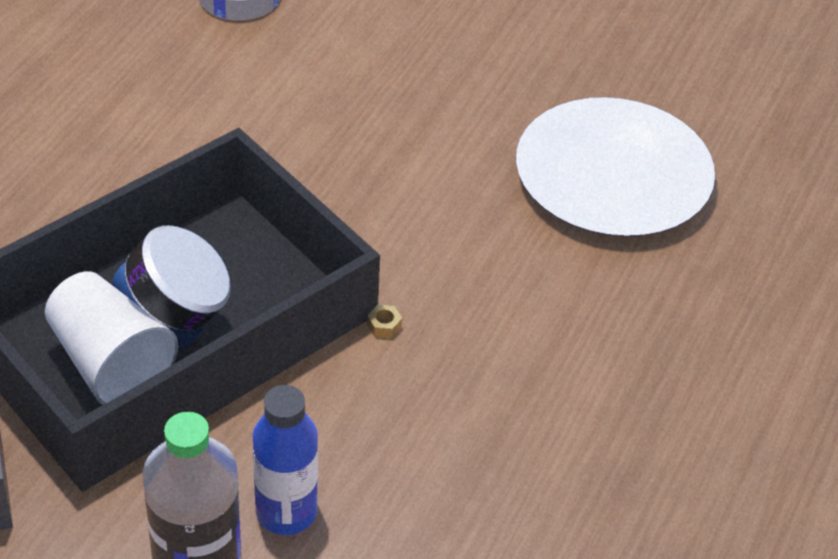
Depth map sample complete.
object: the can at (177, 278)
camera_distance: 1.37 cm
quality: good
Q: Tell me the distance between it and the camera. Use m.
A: About 1.37 metres, going by the photo. Is 1.37 cm a typo?
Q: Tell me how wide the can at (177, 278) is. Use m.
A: roughly 0.08 metres
